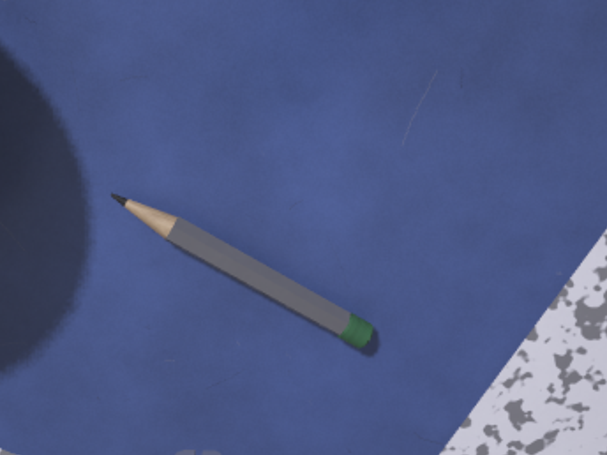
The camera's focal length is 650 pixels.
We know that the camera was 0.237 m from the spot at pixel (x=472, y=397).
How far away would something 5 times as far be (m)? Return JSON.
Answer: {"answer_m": 1.185}
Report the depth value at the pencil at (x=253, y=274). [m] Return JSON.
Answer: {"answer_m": 0.207}
